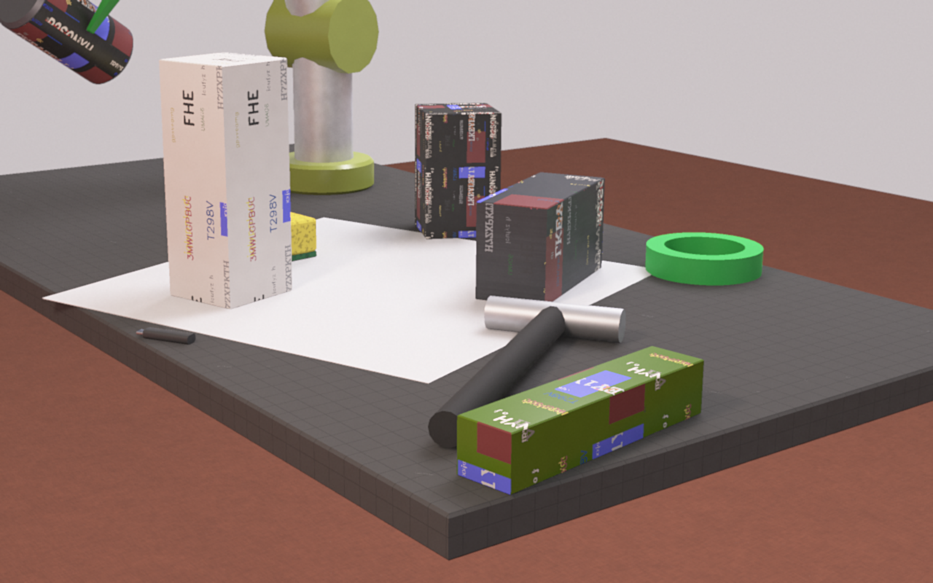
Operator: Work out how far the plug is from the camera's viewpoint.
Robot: Approximately 111.2 centimetres
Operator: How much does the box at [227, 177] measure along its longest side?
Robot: Approximately 21.6 centimetres
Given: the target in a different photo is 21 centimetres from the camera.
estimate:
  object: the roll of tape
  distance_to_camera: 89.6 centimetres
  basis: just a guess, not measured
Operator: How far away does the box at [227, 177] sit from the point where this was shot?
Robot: Approximately 117.4 centimetres
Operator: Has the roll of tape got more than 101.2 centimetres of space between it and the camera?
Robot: Yes
